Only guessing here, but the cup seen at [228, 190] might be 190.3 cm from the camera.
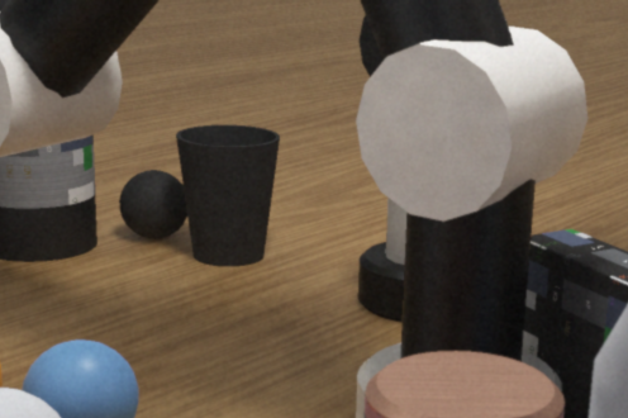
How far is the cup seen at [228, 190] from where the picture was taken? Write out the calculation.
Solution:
Physical size: about 6.1 cm
Opposite edges: (185, 195), (271, 195)
Size in pixels = 271 - 185 = 86 px
Focal length: about 1290 px
Depth = focal length * physical size / size in pixels = 1290 * 6.1 / 86 = 91.5 cm
